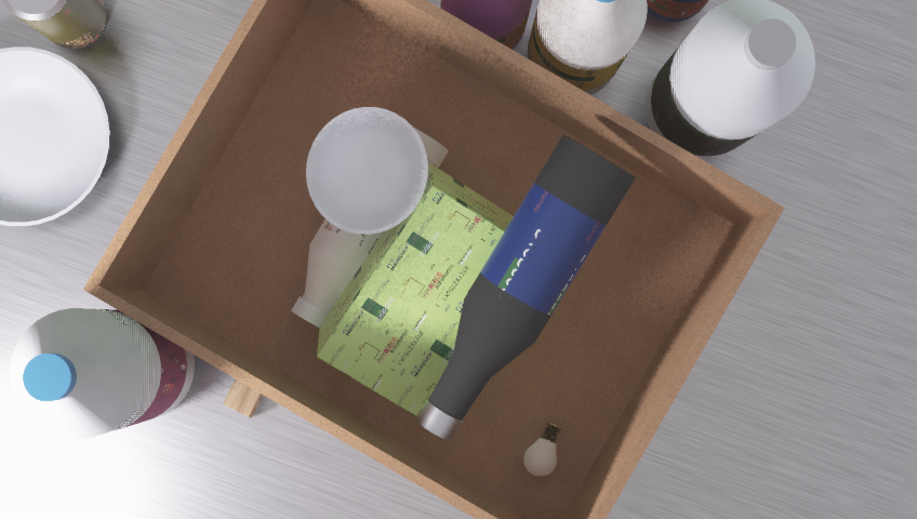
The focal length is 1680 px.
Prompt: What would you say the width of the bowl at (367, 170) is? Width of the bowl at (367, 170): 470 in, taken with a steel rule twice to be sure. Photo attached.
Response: About 3.6 in, going by the photo. Is 470 in a typo?

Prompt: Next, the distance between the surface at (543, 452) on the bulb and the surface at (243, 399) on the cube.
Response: Approx. 9.5 in.

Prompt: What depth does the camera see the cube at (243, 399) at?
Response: Approx. 52.2 in.

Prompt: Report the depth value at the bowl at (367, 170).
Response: Approx. 49.4 in.

